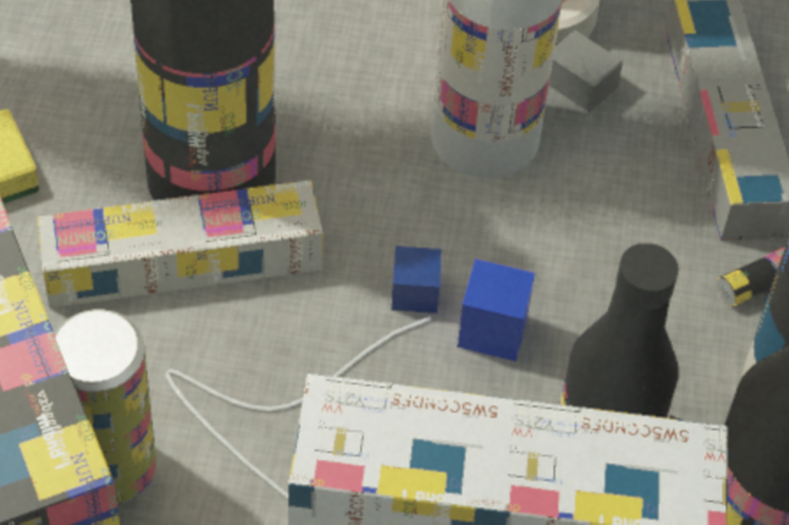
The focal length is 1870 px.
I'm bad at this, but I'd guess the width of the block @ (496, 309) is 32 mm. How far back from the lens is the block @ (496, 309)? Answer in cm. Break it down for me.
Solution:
True size ≈ 4.0 cm
Opposite edges: (463, 302), (526, 317)
Size in the image = sqrt((526 - 463)^2 + (317 - 302)^2) = 65 px
Distance = focal length * true size / size in the image = 1870 * 4.0 / 65 = 115.1 cm
